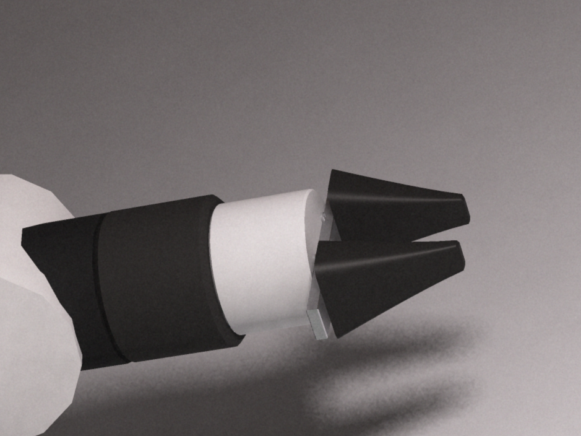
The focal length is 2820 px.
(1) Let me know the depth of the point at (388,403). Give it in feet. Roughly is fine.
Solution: 5 feet.
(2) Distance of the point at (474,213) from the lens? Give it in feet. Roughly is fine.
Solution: 5 feet.
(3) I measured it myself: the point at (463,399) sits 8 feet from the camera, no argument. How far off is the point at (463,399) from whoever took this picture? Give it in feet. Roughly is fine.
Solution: 8 feet.
